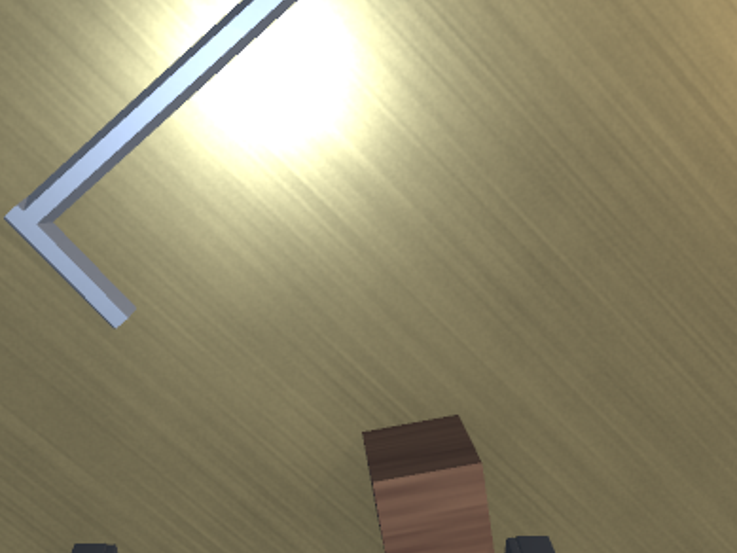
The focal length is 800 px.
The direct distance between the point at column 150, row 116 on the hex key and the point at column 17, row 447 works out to 6.6 centimetres.
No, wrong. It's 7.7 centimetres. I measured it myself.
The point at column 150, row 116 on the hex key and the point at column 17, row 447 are 7.7 centimetres apart.
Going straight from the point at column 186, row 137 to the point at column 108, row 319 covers 3.9 centimetres.
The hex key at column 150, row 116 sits 14.3 centimetres from the camera.
